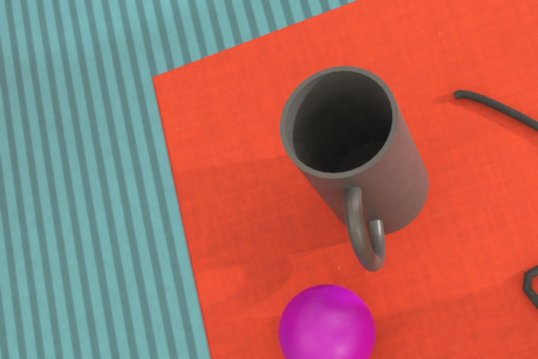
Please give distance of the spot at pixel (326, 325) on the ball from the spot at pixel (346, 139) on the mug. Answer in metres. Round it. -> 0.13 m.
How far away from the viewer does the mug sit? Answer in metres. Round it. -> 0.6 m.
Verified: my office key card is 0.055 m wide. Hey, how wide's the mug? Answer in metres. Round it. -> 0.06 m.
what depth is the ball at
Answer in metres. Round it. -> 0.53 m.
